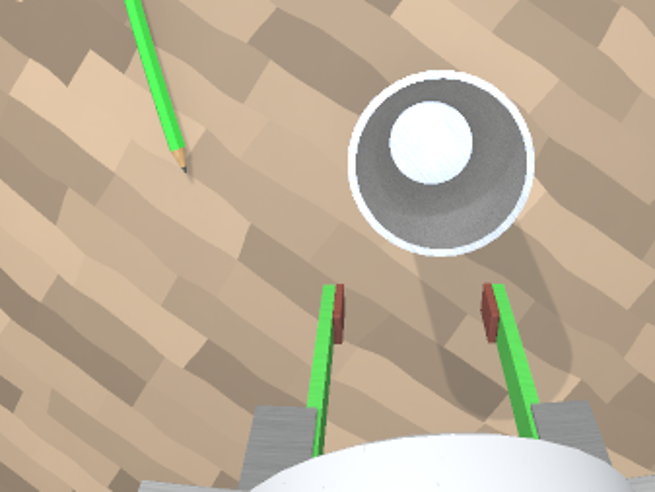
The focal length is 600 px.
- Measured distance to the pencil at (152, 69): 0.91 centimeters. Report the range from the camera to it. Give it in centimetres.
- I think there's been a mix-up: it looks like 31.8 centimeters, not 0.91 centimeters.
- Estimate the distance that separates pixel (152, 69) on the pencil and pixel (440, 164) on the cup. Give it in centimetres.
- approximately 17.1 centimeters
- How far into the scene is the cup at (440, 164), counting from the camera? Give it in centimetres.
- approximately 31.7 centimeters
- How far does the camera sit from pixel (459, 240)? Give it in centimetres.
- approximately 23.7 centimeters
